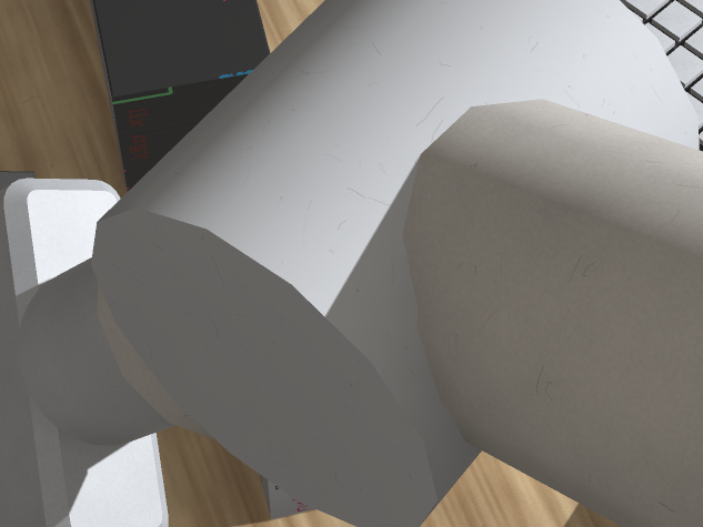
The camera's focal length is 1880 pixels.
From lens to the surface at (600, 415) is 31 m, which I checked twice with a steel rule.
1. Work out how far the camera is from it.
Roughly 30.6 cm. The 31 m figure must have the wrong number or unit.
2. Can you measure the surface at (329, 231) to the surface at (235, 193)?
1.9 cm
